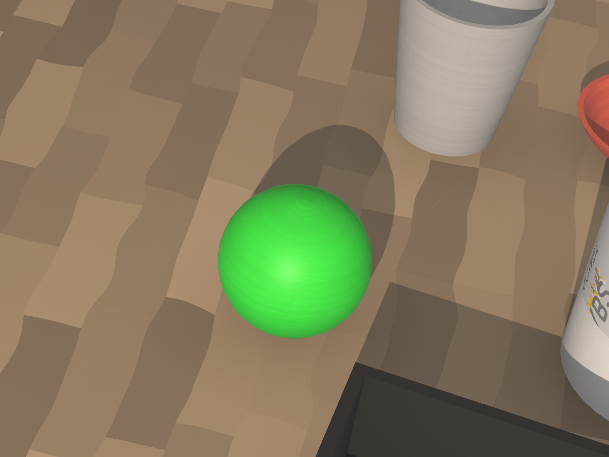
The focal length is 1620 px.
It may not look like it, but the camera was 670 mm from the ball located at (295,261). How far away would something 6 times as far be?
4020 mm
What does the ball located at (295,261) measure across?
around 66 mm
